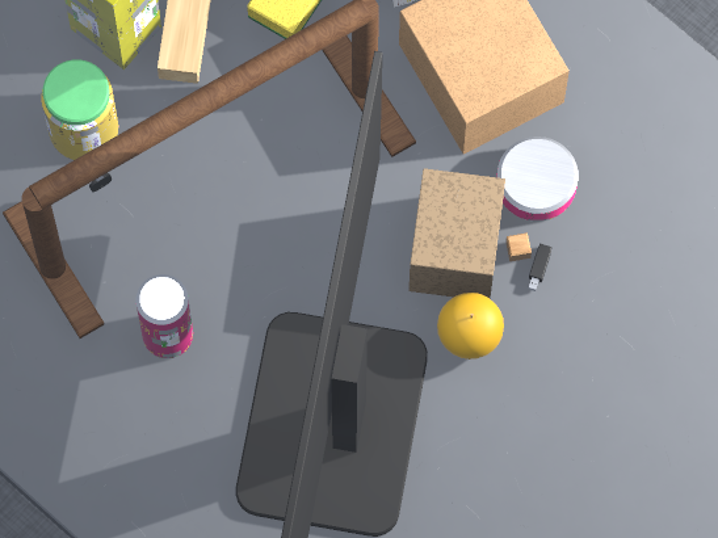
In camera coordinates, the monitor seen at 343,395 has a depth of 3.63 metres.
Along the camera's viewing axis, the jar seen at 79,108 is 3.82 metres out.
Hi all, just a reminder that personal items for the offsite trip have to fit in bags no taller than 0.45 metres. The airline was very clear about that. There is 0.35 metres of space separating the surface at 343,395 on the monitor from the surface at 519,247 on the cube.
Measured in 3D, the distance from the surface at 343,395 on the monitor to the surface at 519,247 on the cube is 0.35 metres.
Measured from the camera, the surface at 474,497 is 3.86 metres away.
